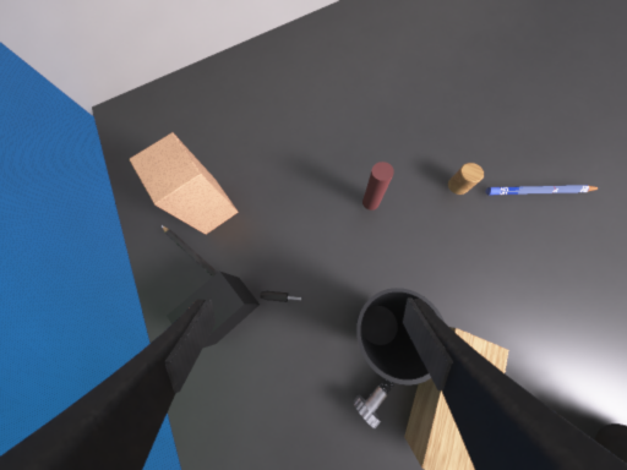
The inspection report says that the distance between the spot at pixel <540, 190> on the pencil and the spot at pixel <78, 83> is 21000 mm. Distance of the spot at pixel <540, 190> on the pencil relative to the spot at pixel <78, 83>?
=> That 21000 mm doesn't fit this picture. I'd estimate 703 mm.
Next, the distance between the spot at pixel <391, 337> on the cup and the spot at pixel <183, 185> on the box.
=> My estimate is 274 mm.
